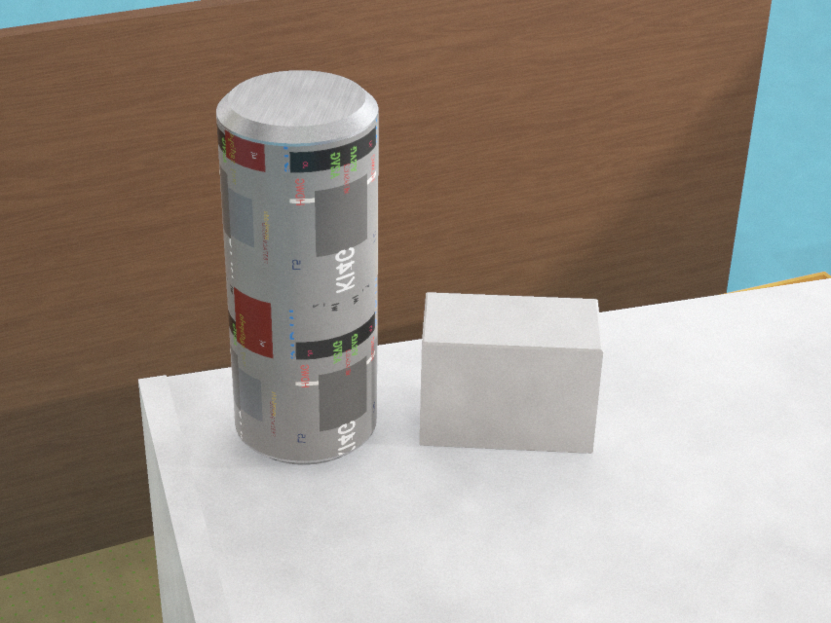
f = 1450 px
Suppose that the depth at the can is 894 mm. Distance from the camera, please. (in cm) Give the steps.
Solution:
Distance = 89.4 cm (your figure)
There's nothing to calculate: the depth is 89.4 cm.
